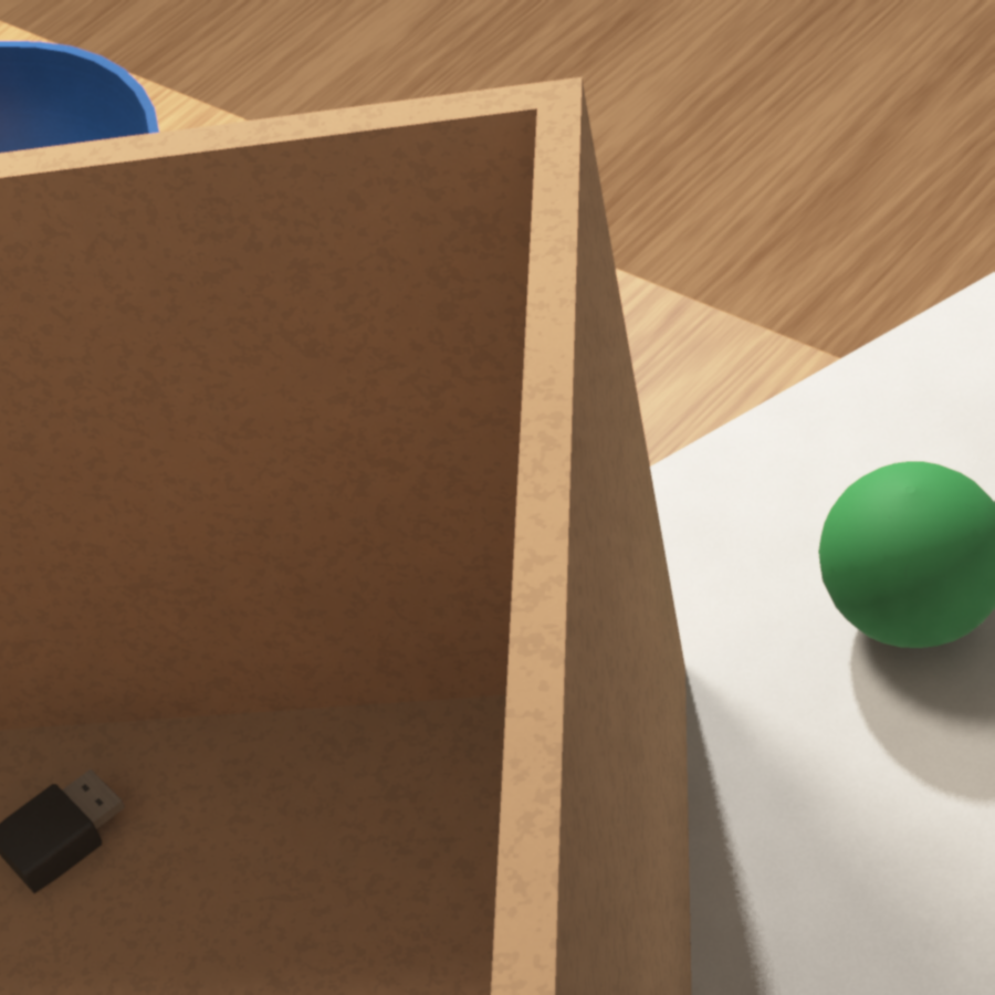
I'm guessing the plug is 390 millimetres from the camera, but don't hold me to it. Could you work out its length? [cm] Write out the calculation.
Distance from the camera ≈ 52.3 cm
Opposite edges: (9, 864), (110, 789)
Span in pixels = √((110 − 9)² + (864 − 789)²) = 126 px
Focal length ≈ 2220 px
Actual span = distance from the camera × span in pixels / focal length = 52.3 × 126 / 2220 = 3.0 cm
